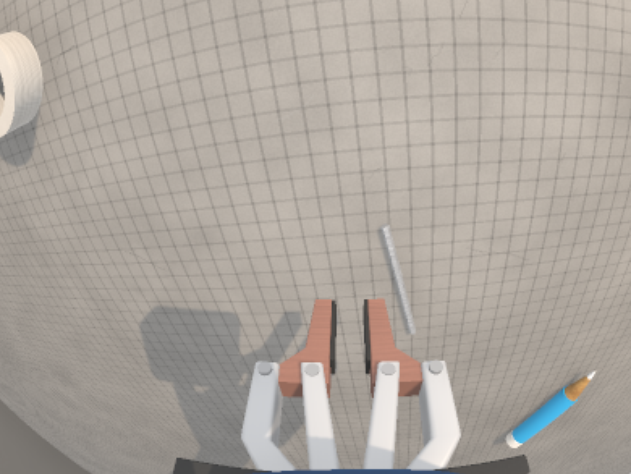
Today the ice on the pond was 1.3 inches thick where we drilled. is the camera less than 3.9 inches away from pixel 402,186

No

